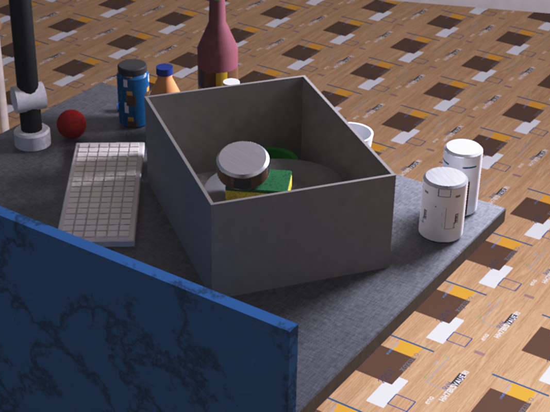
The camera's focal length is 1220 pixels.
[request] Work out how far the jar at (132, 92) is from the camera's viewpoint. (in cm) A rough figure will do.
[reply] 236
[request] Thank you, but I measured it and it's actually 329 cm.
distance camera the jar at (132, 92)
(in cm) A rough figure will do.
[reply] 329
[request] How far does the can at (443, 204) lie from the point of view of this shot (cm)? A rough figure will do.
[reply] 280
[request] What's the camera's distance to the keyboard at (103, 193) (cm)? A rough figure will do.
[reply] 299
